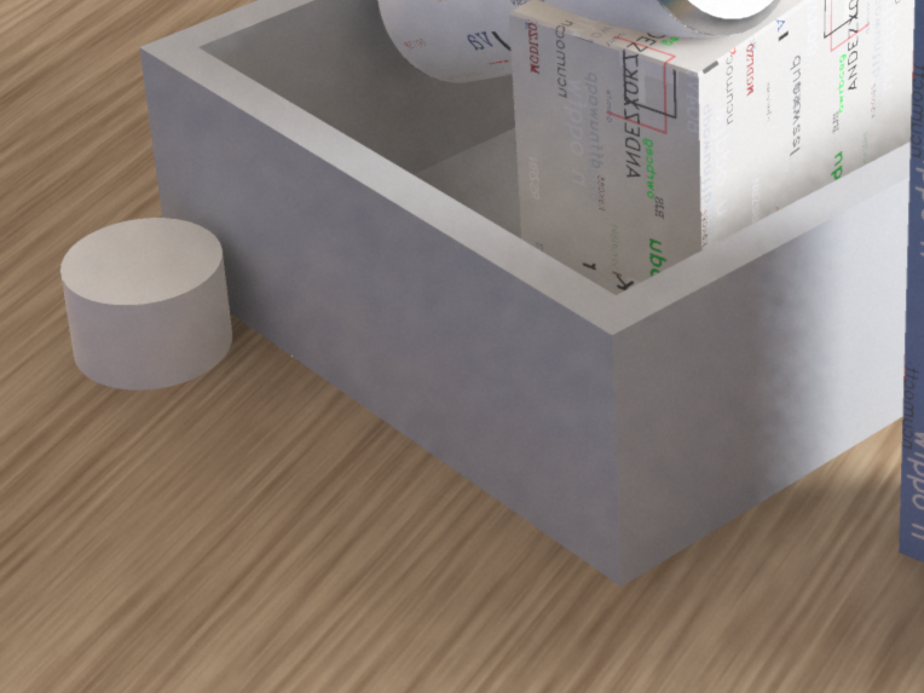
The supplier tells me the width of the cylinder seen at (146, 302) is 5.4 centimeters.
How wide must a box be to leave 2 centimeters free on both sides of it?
9.4 centimeters
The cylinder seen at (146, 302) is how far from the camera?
~90.6 centimeters
